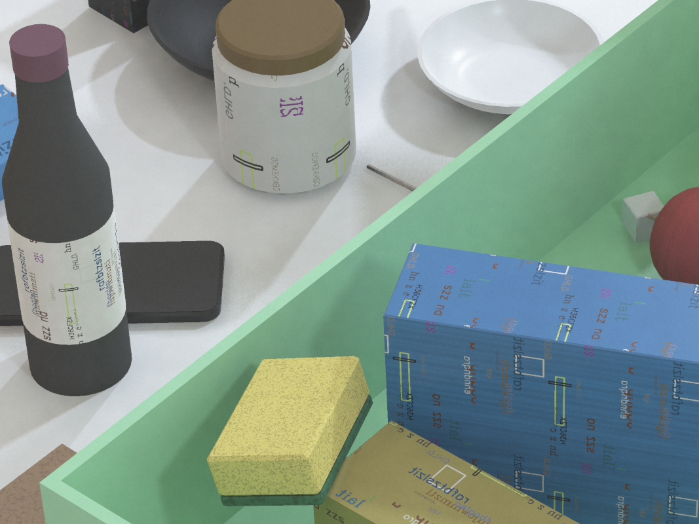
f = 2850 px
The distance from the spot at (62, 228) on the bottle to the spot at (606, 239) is 0.36 metres.
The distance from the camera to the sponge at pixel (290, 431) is 1.43 metres.
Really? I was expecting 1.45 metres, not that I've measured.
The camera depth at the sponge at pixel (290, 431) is 1.43 metres.
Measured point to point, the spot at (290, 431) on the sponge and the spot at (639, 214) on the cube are 0.37 metres apart.
